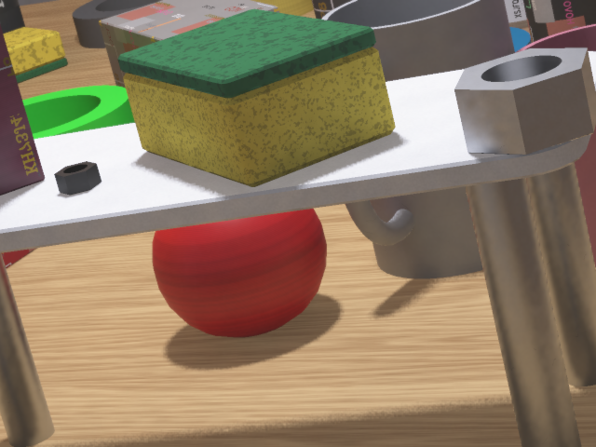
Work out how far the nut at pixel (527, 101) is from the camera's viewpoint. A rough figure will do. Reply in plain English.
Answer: The camera is 55 centimeters from the nut at pixel (527, 101).
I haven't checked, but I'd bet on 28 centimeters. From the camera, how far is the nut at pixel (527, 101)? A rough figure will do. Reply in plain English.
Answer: About 55 centimeters from the camera.
